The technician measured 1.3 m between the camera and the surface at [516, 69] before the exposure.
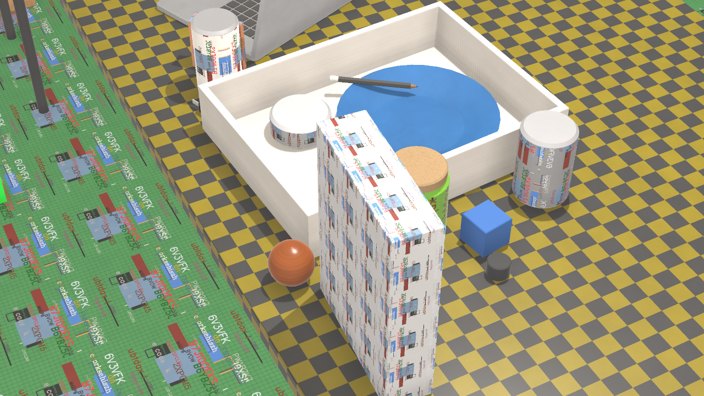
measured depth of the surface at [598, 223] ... 1.204 m.
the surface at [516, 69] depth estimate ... 1.3 m.
